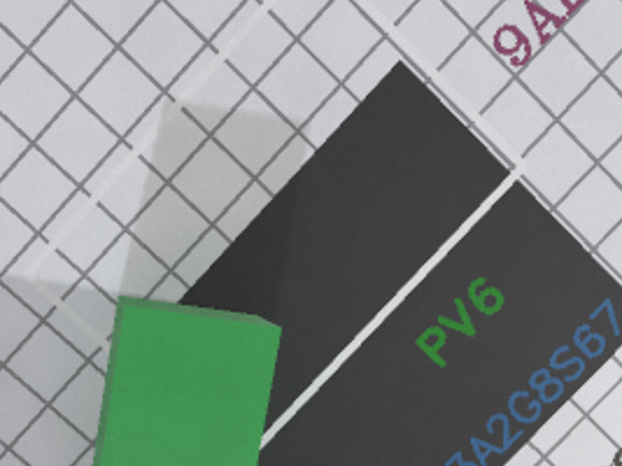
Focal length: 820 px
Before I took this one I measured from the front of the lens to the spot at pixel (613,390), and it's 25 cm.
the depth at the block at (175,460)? 18.9 cm.
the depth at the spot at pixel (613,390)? You said it's 25 cm.
